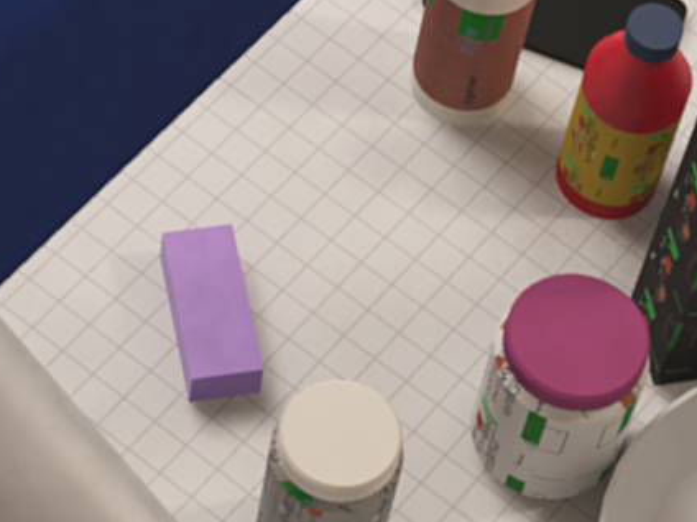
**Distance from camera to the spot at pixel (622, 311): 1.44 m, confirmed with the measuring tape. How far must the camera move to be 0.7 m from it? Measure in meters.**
0.74 m

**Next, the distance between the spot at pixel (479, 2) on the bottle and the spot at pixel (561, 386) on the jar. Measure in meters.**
0.23 m

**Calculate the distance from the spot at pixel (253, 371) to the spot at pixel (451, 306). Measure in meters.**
0.13 m

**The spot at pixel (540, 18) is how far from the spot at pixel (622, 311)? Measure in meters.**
0.27 m

